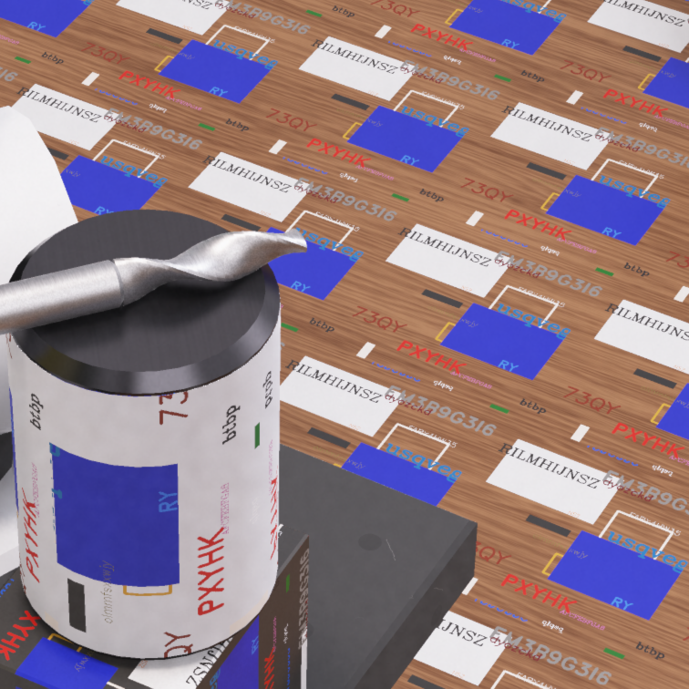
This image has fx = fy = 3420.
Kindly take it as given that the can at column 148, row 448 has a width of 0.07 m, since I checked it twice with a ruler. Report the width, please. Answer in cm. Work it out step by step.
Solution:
Physical size ~ 7.0 cm (given)
Answer: 7.0 cm
